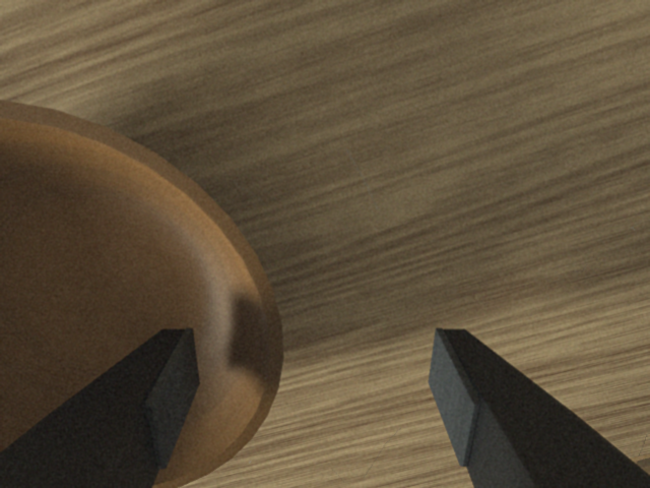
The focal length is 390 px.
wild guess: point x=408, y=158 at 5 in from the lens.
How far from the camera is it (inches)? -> 4 in
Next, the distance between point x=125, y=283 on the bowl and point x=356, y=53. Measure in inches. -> 3 in
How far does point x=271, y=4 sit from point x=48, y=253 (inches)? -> 3 in
